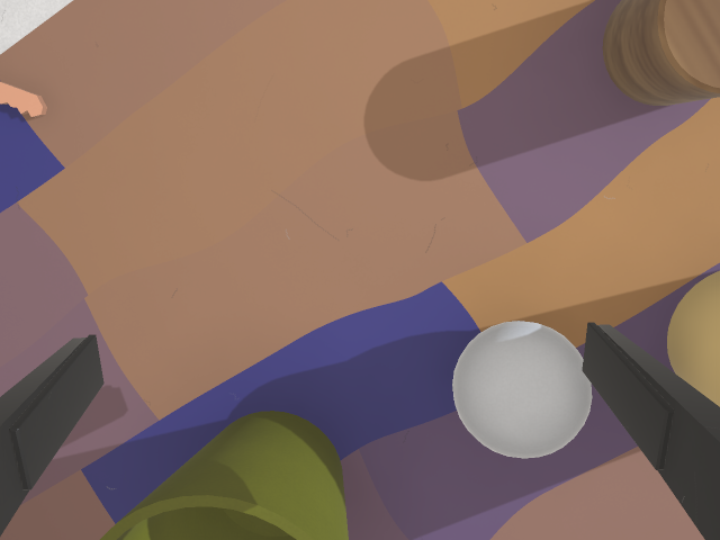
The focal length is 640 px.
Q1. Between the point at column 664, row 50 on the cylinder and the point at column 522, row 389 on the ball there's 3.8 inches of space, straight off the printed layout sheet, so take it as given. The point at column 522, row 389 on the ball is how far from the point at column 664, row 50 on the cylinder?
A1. Straight line: 3.8 inches.

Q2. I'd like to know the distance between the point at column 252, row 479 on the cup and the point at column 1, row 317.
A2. 5 inches

